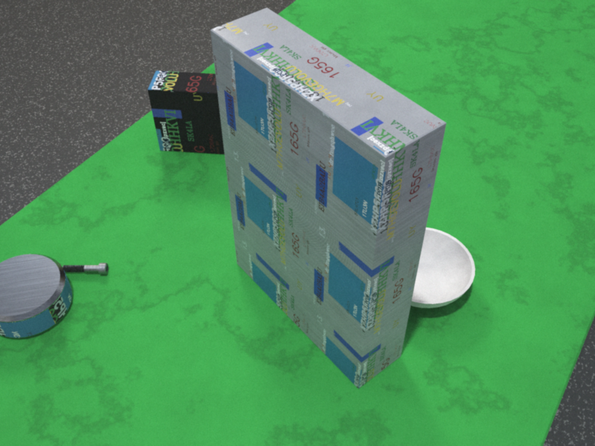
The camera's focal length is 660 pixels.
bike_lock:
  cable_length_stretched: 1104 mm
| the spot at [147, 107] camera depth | 2160 mm |
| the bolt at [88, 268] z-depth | 694 mm |
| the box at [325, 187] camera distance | 478 mm |
